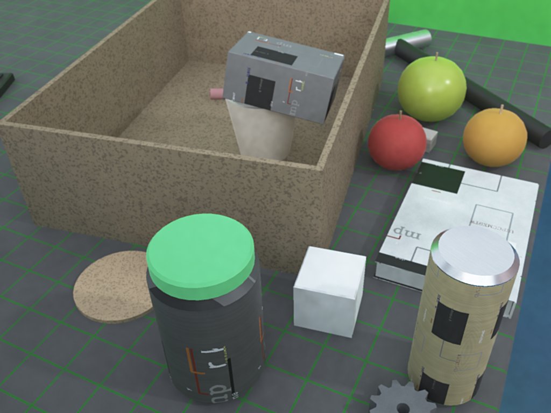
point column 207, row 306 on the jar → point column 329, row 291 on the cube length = 4.8 inches
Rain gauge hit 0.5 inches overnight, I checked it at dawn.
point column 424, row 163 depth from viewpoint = 24.6 inches
